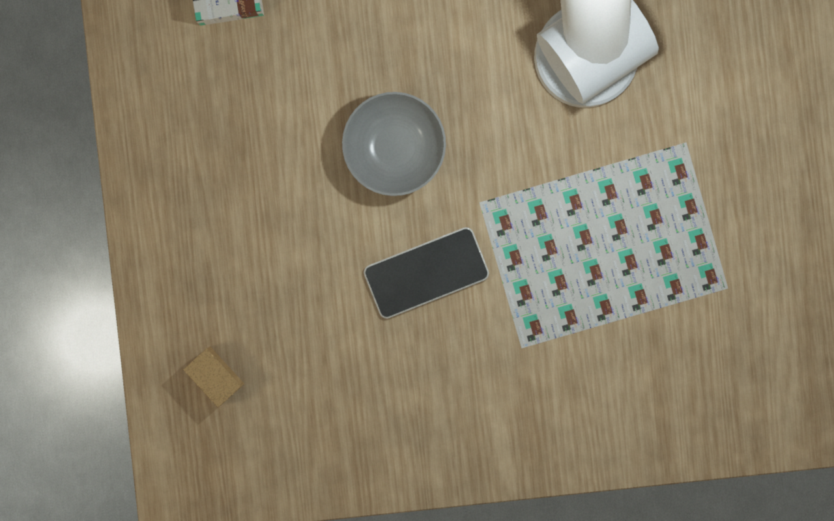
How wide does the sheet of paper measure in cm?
around 21 cm
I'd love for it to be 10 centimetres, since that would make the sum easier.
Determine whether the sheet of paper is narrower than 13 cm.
no
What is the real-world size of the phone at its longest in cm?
around 16 cm
